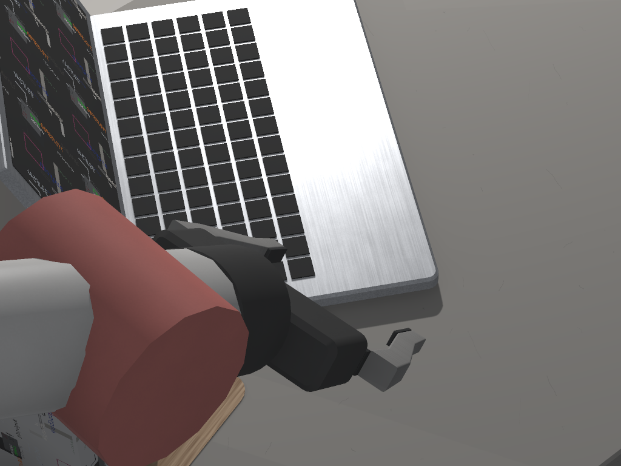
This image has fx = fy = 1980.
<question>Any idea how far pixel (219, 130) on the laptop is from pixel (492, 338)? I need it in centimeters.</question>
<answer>25.5 centimetres</answer>
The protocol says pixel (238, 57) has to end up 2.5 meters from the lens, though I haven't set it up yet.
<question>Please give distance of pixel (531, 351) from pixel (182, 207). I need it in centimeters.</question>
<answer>26 centimetres</answer>
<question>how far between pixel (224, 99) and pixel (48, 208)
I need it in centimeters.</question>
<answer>57.8 centimetres</answer>
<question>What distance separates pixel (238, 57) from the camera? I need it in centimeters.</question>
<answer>145.7 centimetres</answer>
